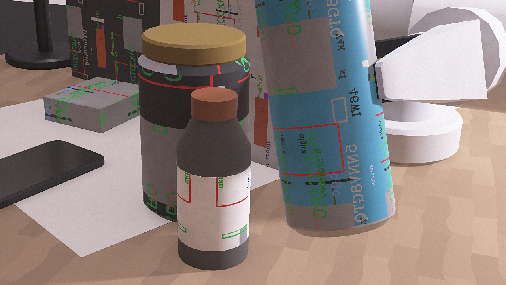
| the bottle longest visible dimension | 12.2 centimeters |
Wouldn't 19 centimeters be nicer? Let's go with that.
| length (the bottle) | 12.2 centimeters |
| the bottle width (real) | 4.8 centimeters |
